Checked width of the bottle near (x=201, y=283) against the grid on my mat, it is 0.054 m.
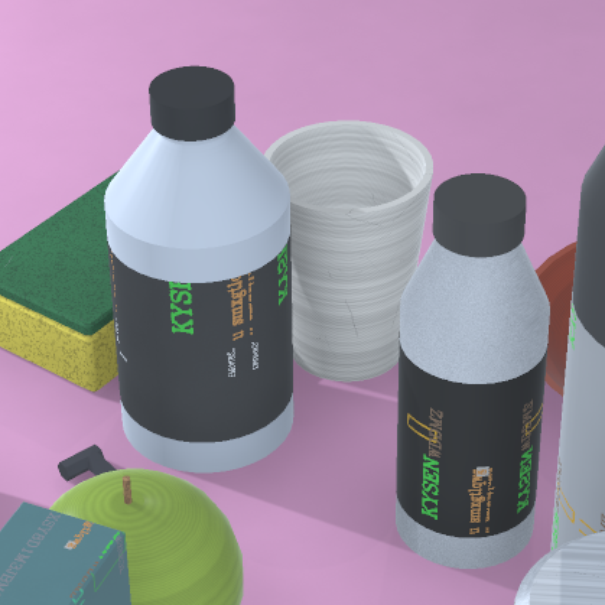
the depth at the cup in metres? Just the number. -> 0.613
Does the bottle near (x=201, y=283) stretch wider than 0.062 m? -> no
